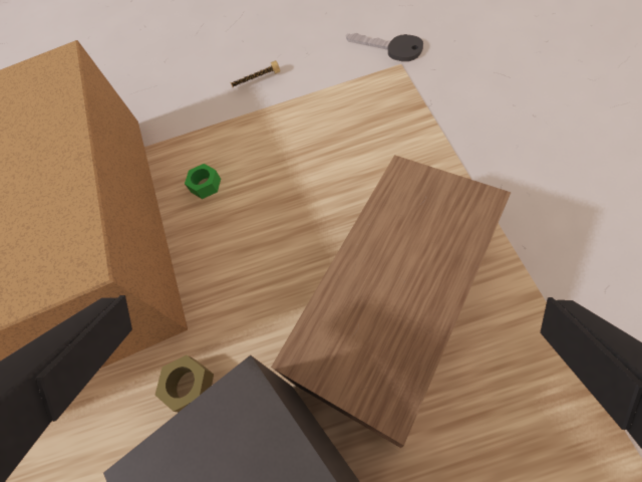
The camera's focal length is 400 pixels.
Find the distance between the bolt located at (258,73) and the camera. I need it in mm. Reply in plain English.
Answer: The distance between the lens and the bolt located at (258,73) is 258 mm.
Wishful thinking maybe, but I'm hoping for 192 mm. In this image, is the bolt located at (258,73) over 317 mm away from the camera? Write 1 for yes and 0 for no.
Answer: 0
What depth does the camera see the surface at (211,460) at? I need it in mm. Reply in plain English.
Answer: The z-distance from the camera to the surface at (211,460) is 104 mm.
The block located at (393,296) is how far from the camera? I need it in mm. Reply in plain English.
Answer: The camera sees the block located at (393,296) at a depth of 142 mm.
